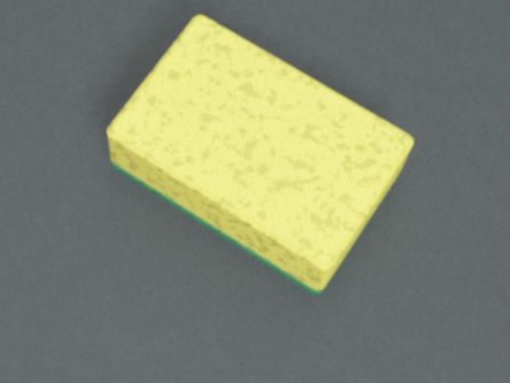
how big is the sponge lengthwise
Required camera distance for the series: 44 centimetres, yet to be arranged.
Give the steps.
Depth: about 44.0 cm
Edges: (146, 78), (369, 220)
Apparent span = sqrt((369 - 146)^2 + (220 - 78)^2) = 264 px
Focal length: about 1140 px
Physical span = depth * apparent span / focal length = 44.0 * 264 / 1140 = 10.2 cm
